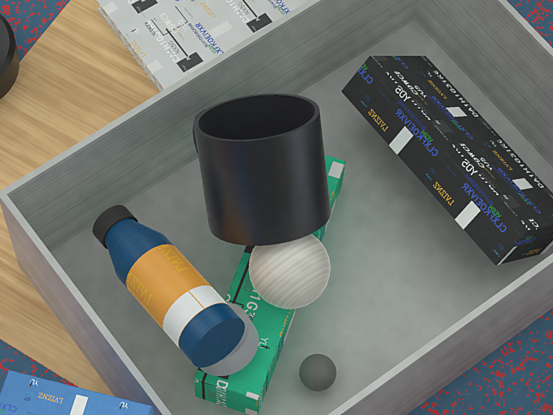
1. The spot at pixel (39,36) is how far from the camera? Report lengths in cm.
122 centimeters
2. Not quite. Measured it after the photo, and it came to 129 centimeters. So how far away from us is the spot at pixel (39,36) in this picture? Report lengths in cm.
129 centimeters
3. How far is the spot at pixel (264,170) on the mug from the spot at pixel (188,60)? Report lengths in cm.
23 centimeters
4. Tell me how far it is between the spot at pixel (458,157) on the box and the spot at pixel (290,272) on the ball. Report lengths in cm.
16 centimeters
